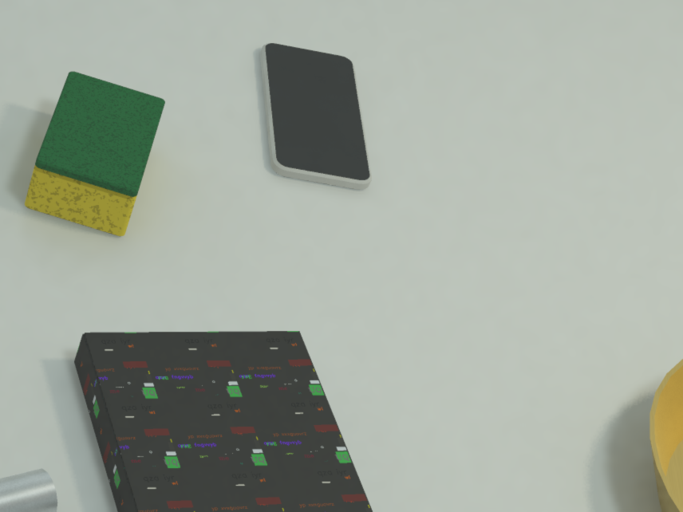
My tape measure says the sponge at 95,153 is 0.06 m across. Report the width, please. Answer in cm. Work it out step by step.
Physical size ≈ 6.0 cm (from the question)
So the width is 6.0 cm.
